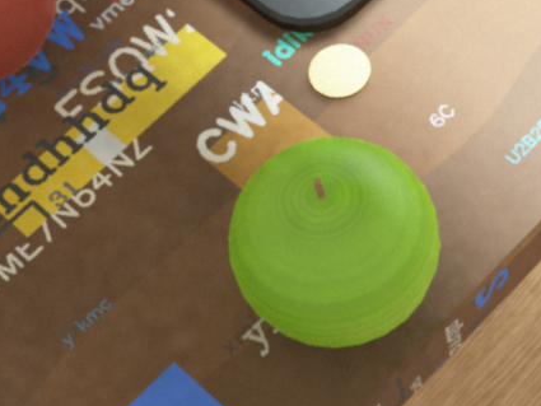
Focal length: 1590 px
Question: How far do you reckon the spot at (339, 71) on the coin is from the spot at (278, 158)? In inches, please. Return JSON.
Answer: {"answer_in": 3.6}

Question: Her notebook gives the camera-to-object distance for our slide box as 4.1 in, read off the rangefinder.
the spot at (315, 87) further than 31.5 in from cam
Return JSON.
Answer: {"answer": false}

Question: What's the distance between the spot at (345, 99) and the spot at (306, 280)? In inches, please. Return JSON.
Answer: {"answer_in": 4.7}

